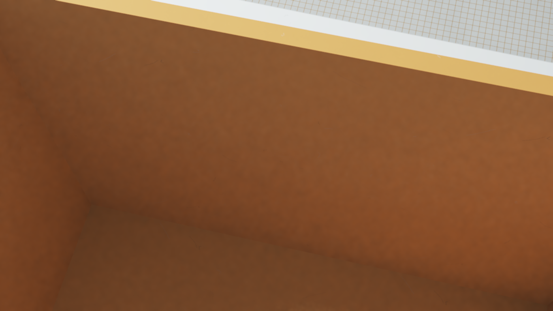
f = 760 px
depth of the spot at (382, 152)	32.6 cm
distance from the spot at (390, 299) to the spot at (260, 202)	10.6 cm
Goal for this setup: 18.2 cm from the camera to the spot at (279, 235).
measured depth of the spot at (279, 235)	44.8 cm
